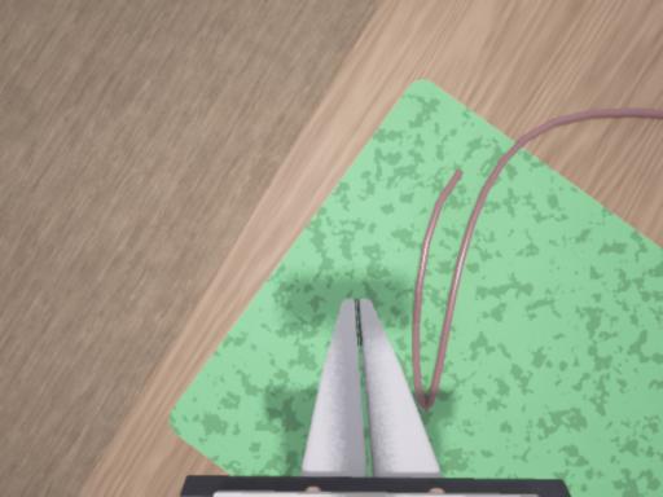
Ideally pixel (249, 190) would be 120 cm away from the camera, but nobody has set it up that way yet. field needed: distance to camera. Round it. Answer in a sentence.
Along the camera's viewing axis, pixel (249, 190) is 102 cm out.
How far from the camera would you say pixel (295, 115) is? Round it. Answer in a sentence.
The camera sees pixel (295, 115) at a depth of 102 cm.
